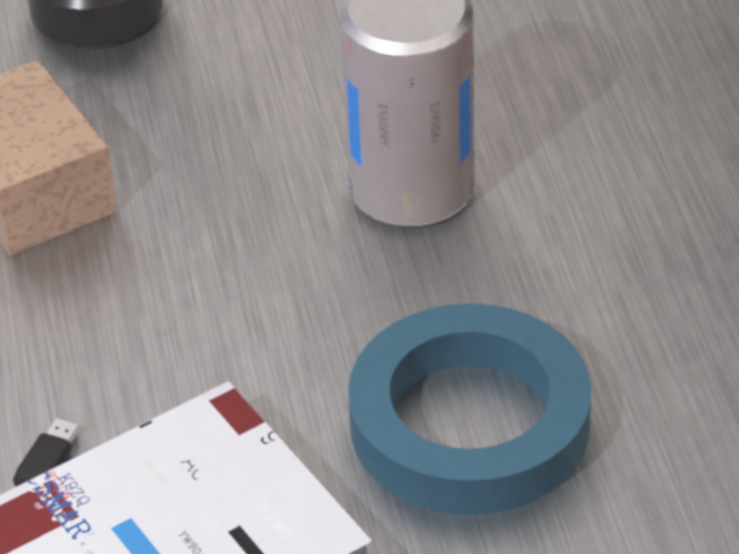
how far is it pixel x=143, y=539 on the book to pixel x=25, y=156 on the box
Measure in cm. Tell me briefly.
I get 25.3 cm.
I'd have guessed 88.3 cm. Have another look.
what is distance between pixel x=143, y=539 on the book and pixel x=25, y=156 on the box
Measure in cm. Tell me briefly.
Around 25.3 cm.
